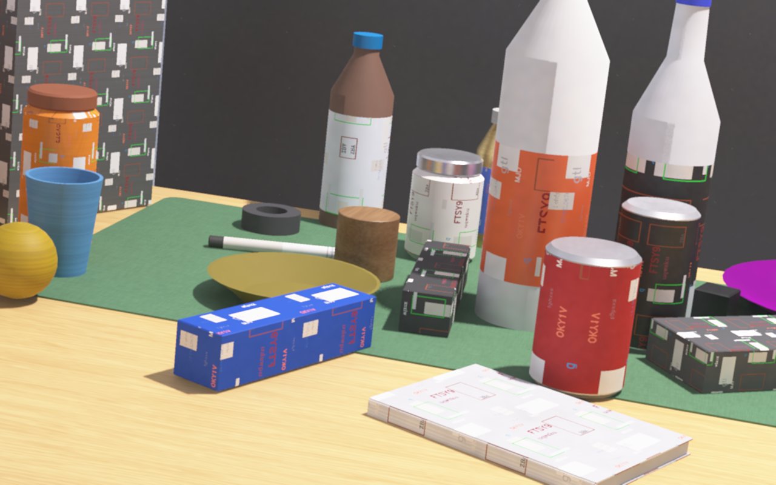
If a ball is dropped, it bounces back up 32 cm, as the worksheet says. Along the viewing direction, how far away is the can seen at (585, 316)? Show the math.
True size ≈ 12.4 cm
Edge pixels: (574, 396), (595, 238)
Size in pixels = √((595 − 574)² + (396 − 238)²) = 159 px
Focal length ≈ 1640 px
Depth = focal length × true size / size in pixels = 1640 × 12.4 / 159 = 127.9 cm
